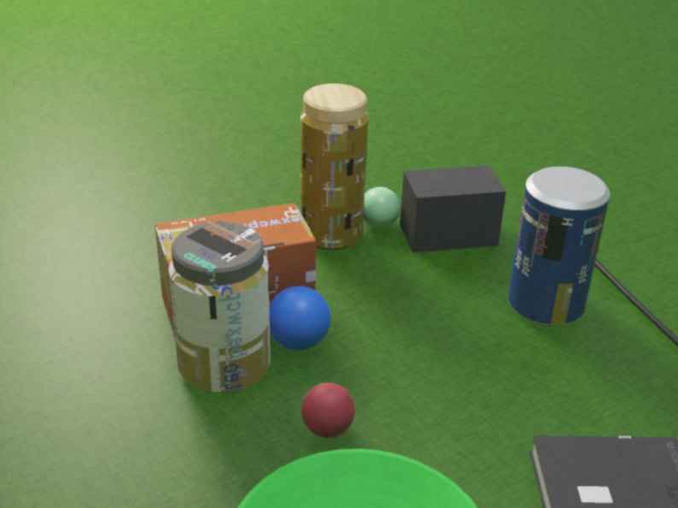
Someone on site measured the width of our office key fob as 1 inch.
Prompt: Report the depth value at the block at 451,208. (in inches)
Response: 33.3

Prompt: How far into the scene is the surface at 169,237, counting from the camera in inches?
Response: 29.1

